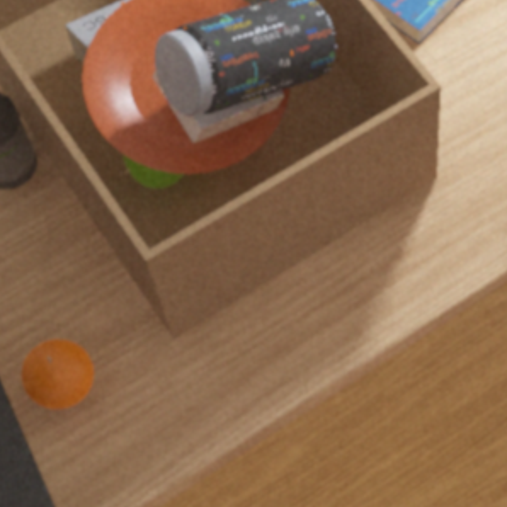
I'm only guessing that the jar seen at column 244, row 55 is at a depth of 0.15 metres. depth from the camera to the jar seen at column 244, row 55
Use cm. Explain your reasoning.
Physical span ≈ 15.9 cm
Opposite edges: (161, 81), (330, 25)
Span in pixels = √((330 - 161)² + (81 - 25)²) = 178 px
Focal length ≈ 1500 px
Depth = focal length × physical span / span in pixels = 1500 × 15.9 / 178 = 134.0 cm
